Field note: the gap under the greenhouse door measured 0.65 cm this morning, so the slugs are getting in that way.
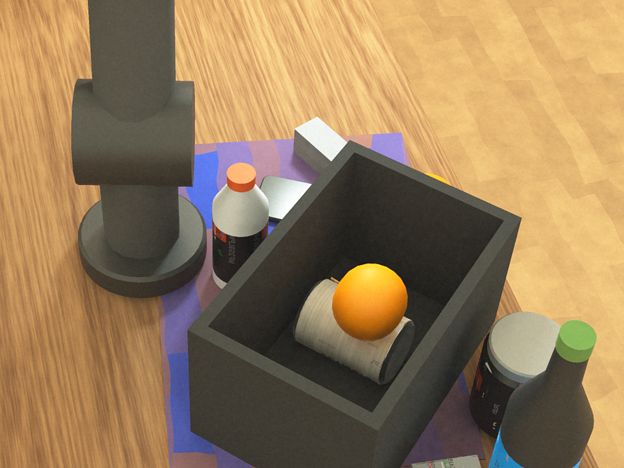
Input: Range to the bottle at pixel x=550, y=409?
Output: 107.1 cm
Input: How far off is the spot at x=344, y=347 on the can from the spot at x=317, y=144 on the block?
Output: 31.4 cm
